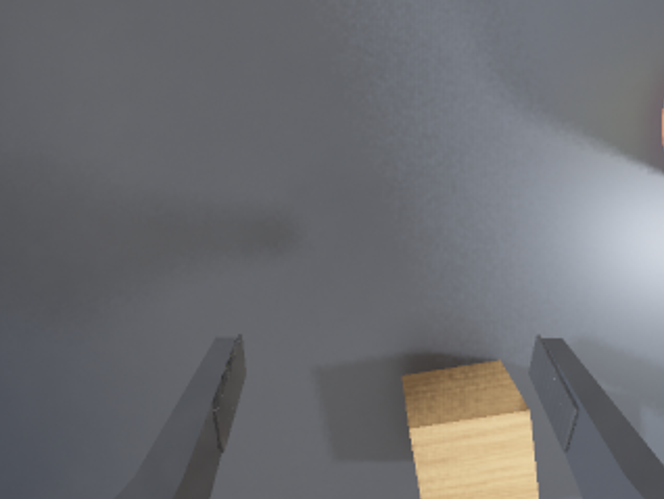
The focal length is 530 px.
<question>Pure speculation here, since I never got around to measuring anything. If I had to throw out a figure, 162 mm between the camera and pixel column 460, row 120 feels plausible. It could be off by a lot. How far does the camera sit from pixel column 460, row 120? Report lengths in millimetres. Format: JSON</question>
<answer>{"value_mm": 216}</answer>
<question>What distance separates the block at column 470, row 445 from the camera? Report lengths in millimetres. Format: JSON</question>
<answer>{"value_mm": 196}</answer>
